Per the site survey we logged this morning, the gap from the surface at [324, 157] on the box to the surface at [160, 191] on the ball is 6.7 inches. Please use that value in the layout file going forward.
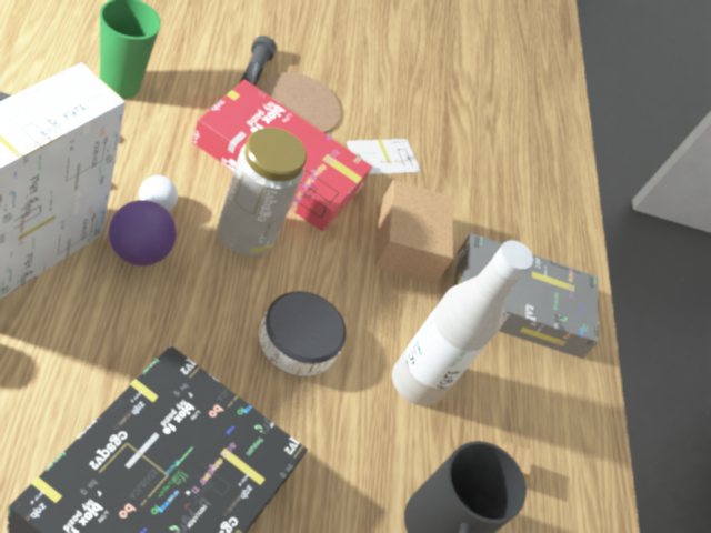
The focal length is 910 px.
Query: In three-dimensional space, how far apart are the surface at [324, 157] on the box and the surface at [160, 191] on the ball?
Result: 6.7 inches
